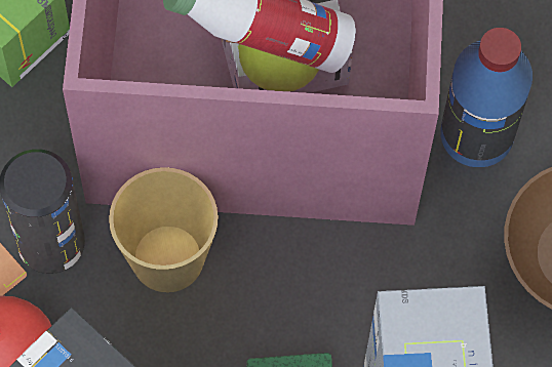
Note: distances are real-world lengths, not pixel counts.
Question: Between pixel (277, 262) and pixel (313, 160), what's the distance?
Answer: 0.13 m

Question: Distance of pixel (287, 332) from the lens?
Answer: 1.57 m

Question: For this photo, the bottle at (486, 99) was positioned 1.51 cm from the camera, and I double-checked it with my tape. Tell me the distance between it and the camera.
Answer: That 1.51 cm doesn't fit this picture. I'd estimate 1.51 m.

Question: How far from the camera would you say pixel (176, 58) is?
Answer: 1.65 m

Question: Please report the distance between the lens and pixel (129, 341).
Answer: 1.57 m

